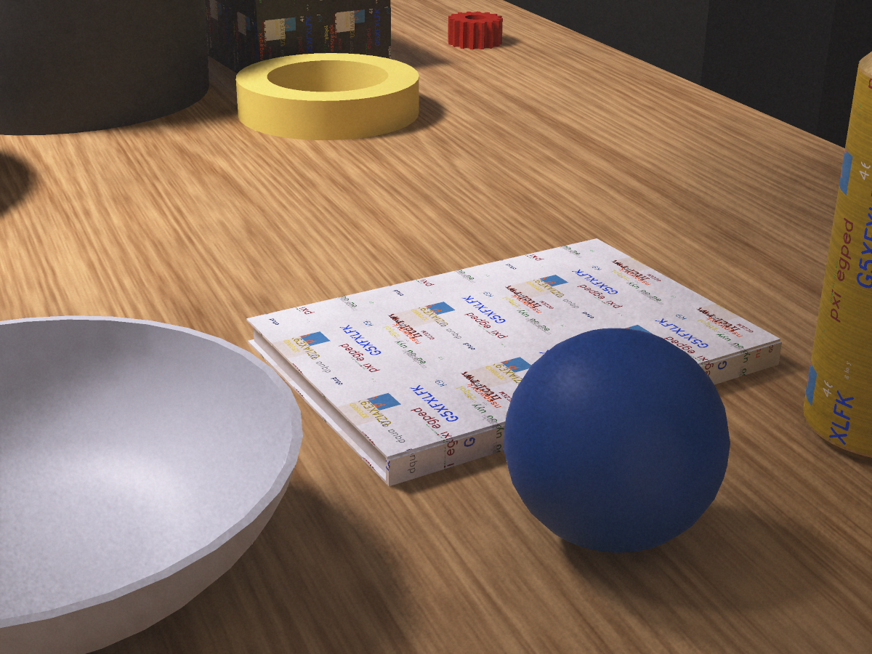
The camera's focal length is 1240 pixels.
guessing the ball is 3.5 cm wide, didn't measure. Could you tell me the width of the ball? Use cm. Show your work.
Distance ≈ 35.9 cm
Opposite edges: (505, 424), (728, 456)
Size in pixels = √((728 - 505)² + (456 - 424)²) = 225 px
Actual size = distance × size in pixels / focal length = 35.9 × 225 / 1240 = 6.5 cm
